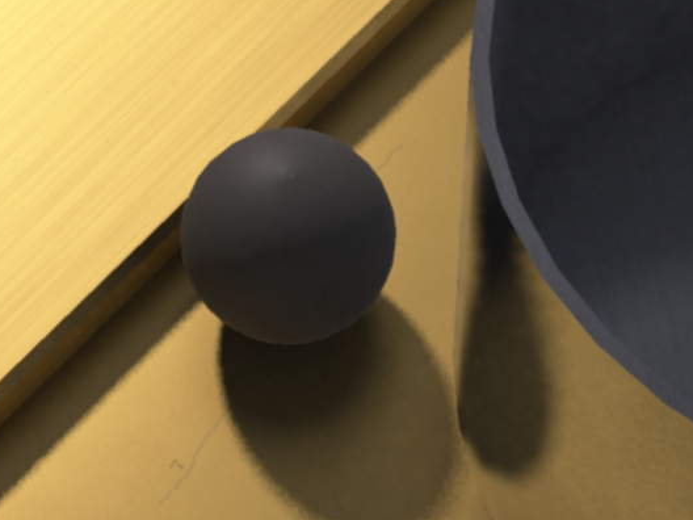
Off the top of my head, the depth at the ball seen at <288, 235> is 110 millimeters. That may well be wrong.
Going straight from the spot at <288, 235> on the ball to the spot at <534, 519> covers 67 millimeters.
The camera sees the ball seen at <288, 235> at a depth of 613 millimeters.
